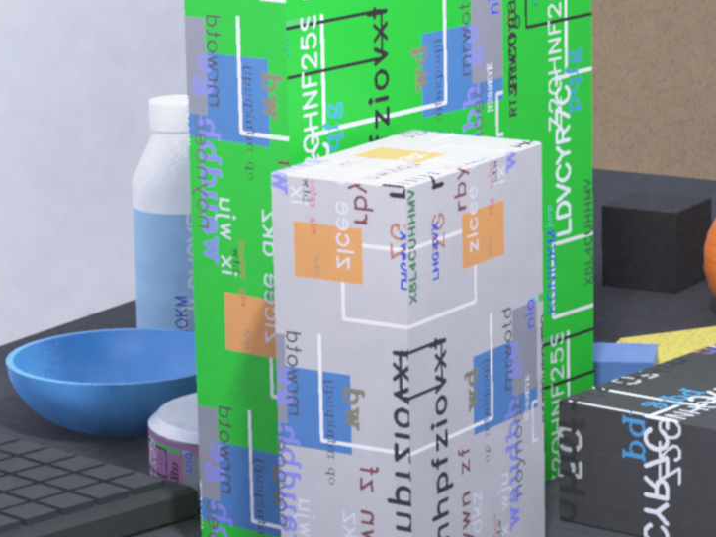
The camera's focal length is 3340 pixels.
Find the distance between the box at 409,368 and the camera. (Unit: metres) 1.21 meters.
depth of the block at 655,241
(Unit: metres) 1.75 meters.
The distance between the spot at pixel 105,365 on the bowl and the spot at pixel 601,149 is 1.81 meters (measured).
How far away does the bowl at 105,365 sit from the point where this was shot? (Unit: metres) 1.56 meters.
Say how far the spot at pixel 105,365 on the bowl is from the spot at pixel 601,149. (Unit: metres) 1.81 meters.
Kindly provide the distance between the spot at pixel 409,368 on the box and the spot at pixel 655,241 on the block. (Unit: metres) 0.56 meters.
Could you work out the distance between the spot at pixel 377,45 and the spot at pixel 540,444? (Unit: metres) 0.17 meters.
